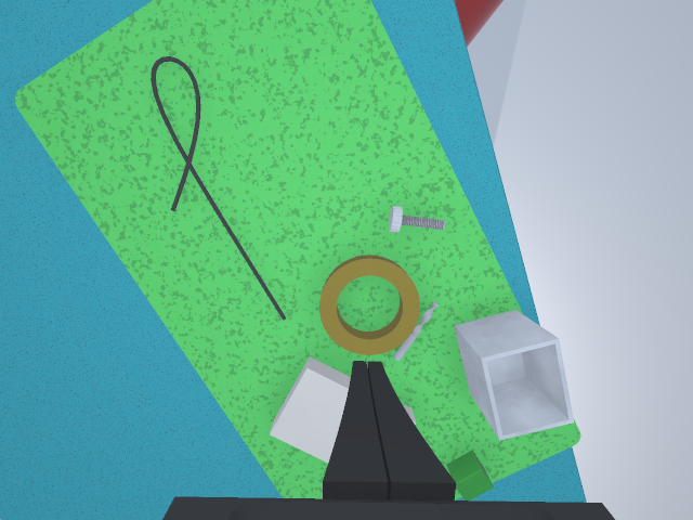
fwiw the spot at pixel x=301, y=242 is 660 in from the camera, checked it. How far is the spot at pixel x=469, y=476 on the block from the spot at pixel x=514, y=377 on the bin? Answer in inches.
5.2 in
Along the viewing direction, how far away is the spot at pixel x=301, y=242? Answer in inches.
I think there's been a mix-up: it looks like 15.7 in, not 660 in.
